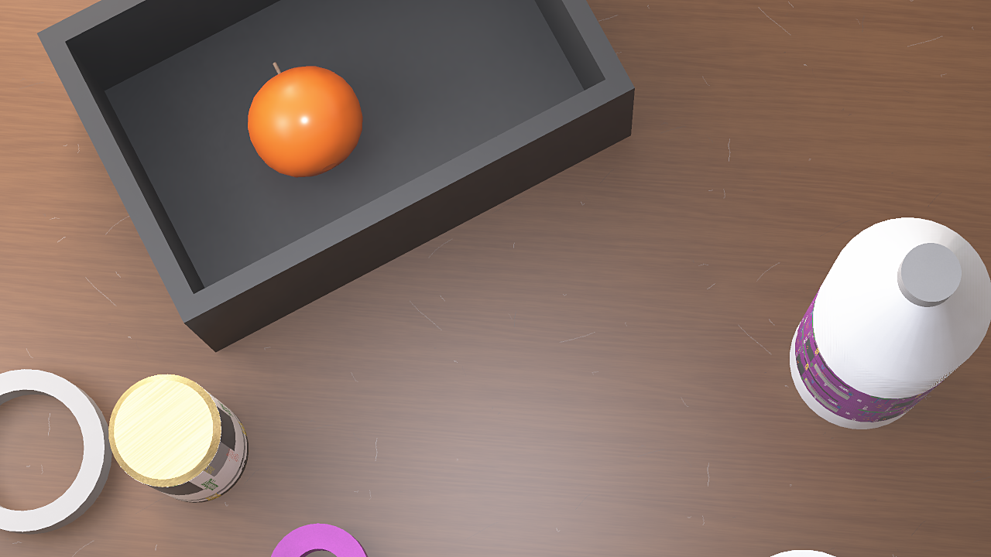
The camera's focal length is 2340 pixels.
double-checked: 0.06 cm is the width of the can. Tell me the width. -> It looks closer to 0.06 m, so I'd double-check that 0.06 cm.
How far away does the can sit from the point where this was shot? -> 1.36 m
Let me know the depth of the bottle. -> 1.21 m
